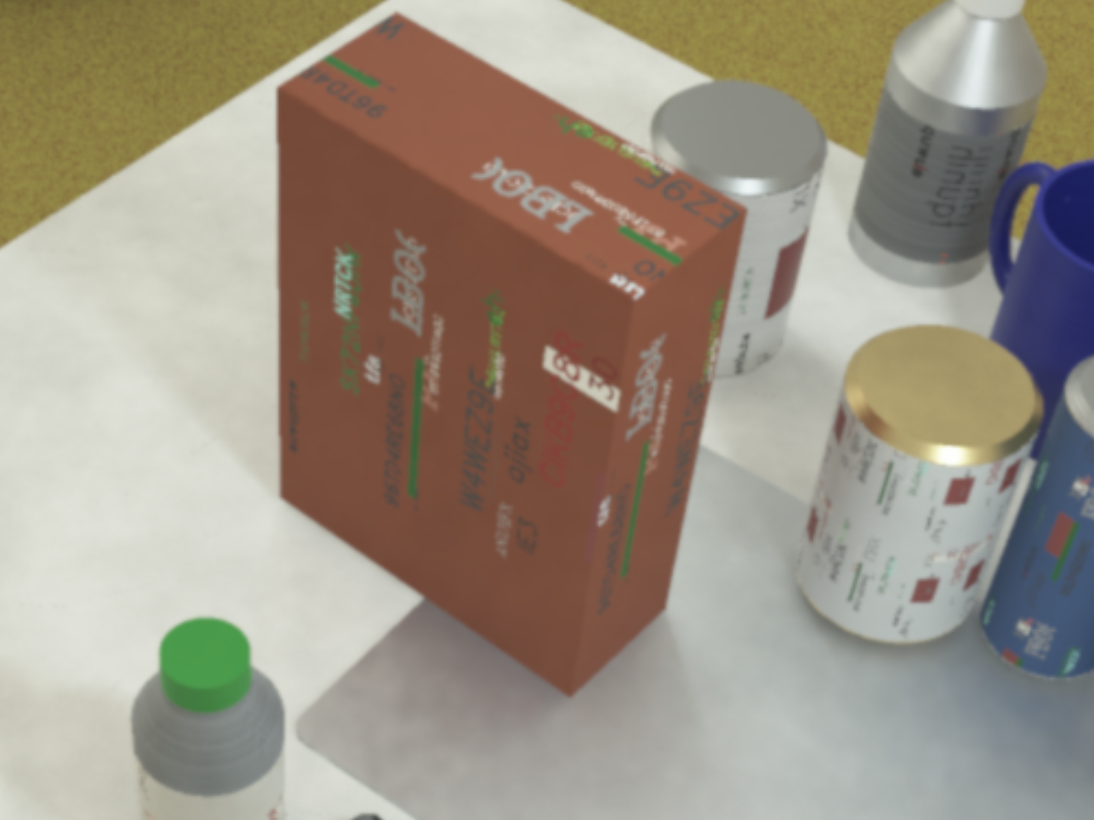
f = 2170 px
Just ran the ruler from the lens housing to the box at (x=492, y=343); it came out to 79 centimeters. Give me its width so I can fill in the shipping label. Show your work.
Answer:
Distance = 79.0 cm (from the question)
Edge pixels: (279, 240), (694, 472)
Size in the image = sqrt((694 - 279)^2 + (472 - 240)^2) = 475 px
Real size = distance * size in the image / focal length = 79.0 * 475 / 2170 = 17.3 cm
